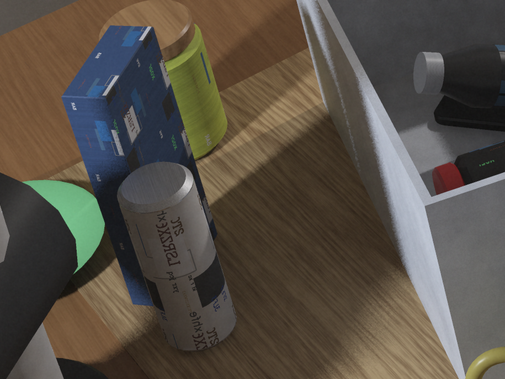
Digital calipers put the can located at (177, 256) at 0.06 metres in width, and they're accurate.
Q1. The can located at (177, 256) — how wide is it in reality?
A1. 0.06 metres

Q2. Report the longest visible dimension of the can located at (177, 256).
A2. 0.16 metres end to end.

